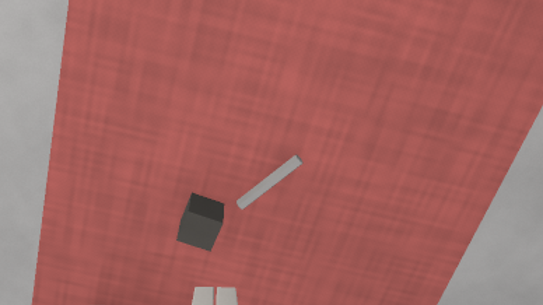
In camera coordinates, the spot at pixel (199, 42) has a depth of 24.6 centimetres.
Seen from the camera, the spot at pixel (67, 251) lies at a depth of 29.8 centimetres.
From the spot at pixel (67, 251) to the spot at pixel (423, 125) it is 23.6 centimetres.
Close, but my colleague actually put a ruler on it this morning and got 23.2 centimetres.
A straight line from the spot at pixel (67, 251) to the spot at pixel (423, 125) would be 23.2 centimetres long.
